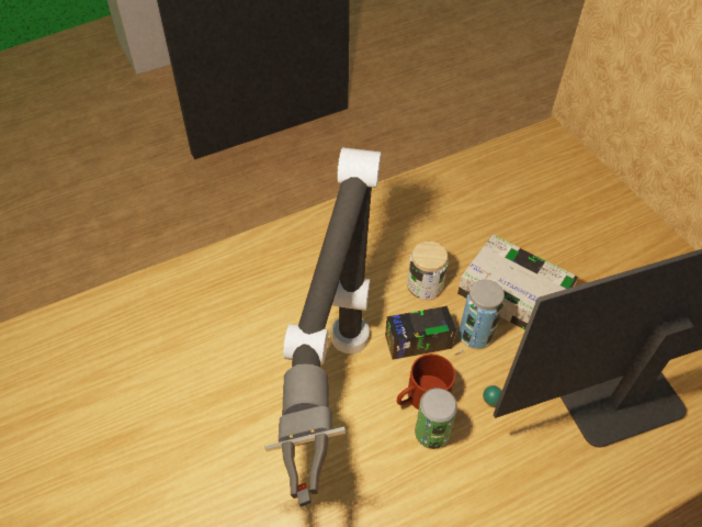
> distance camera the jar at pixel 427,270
approx. 57.3 in
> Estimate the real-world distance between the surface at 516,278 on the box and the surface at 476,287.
approx. 6.5 in
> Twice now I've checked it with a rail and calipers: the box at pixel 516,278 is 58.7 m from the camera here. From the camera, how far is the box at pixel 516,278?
I think there's been a mix-up: it looks like 58.7 in, not 58.7 m.
